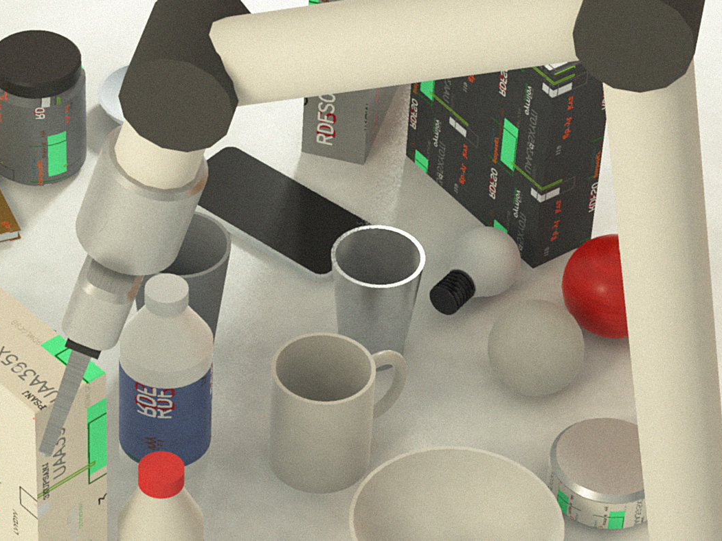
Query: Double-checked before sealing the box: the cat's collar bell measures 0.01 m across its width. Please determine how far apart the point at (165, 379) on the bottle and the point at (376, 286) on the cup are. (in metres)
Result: 0.19 m
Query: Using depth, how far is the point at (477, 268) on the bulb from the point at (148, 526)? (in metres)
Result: 0.43 m
